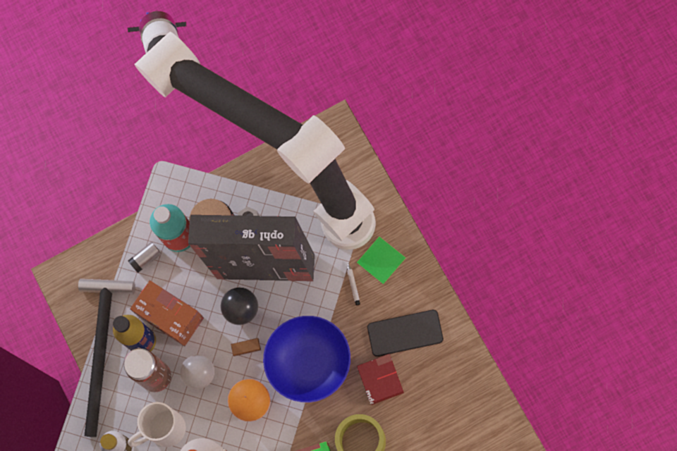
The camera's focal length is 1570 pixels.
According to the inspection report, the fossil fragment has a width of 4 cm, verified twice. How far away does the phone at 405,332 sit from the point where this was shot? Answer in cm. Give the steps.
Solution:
Physical size ≈ 6.8 cm
Edges: (401, 316), (408, 349)
Size in the image = √((408 − 401)² + (349 − 316)²) = 34 px
Depth = focal length × physical size ÷ size in the image = 1570 × 6.8 ÷ 34 = 314.0 cm
